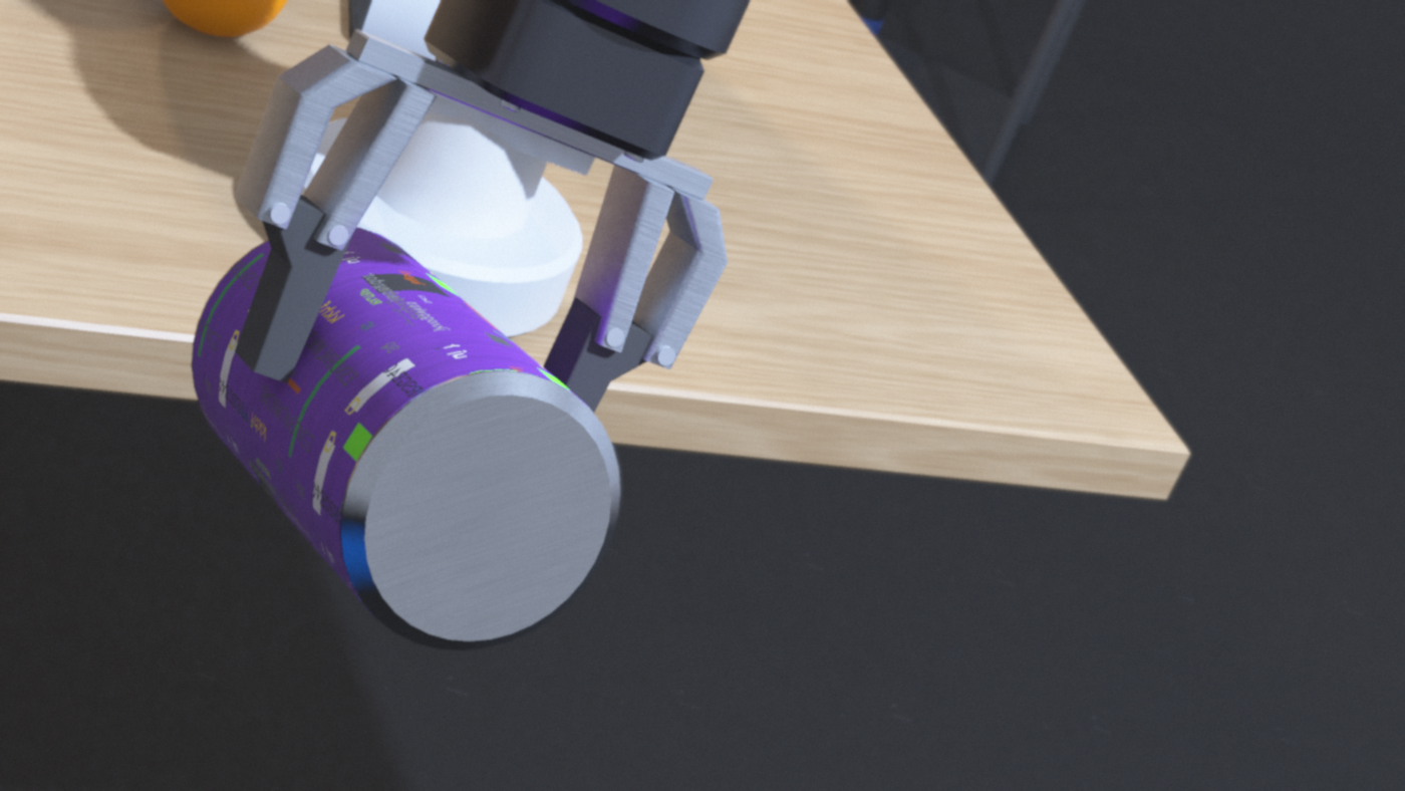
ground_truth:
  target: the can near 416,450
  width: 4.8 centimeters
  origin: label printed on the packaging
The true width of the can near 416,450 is 4.8 centimeters.
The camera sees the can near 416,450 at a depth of 50.8 centimeters.
